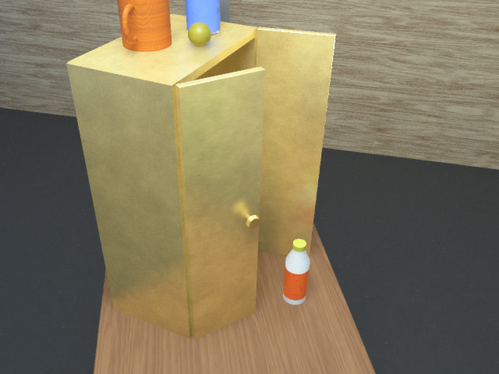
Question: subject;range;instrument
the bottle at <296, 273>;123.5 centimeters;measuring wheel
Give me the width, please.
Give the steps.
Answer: Depth ≈ 123.5 cm (as stated)
Endpoints: (284, 270), (308, 272)
Size in pixels = √((308 − 284)² + (272 − 270)²) = 24 px
Focal length ≈ 500 px
Actual size = depth × size in pixels / focal length = 123.5 × 24 / 500 = 5.9 cm
